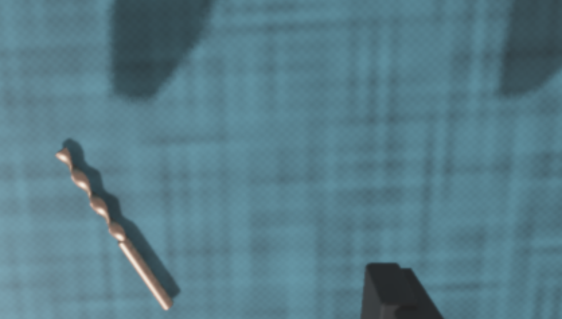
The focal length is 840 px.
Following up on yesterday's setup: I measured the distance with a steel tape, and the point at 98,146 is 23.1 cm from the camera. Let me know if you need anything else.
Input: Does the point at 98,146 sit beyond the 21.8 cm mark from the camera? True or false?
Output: true
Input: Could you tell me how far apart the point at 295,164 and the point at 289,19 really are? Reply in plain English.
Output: I get 4.2 cm.
